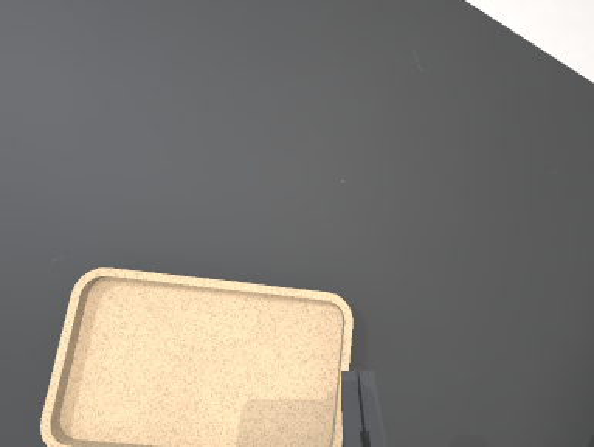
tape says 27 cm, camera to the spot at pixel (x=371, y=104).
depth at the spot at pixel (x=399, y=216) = 25.7 cm
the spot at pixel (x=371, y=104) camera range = 27 cm
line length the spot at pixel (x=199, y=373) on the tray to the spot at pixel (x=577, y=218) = 28.6 cm
